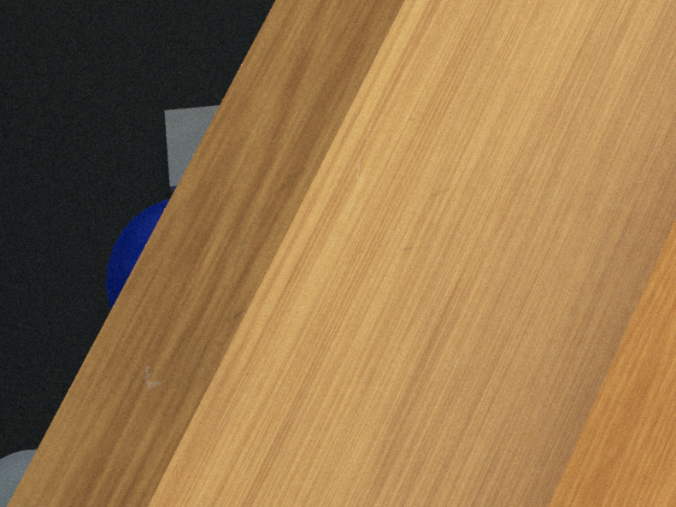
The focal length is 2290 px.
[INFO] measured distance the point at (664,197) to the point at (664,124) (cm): 22
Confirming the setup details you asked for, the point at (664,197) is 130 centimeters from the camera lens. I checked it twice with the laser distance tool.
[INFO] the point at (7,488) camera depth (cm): 74
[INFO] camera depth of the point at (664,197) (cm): 130
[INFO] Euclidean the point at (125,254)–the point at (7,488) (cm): 9
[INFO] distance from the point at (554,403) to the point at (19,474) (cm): 44
